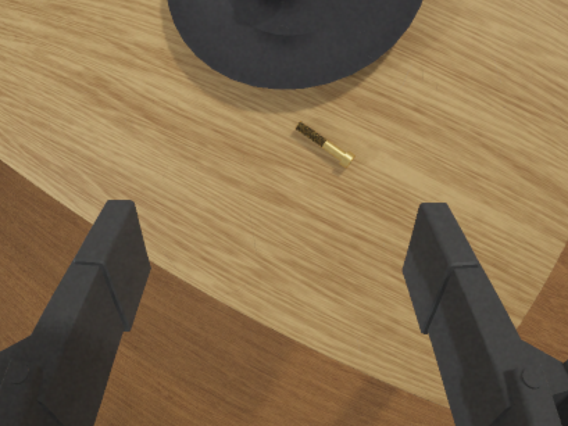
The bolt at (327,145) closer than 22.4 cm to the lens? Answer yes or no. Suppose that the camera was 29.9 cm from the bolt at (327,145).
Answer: No
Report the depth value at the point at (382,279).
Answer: 31.8 cm
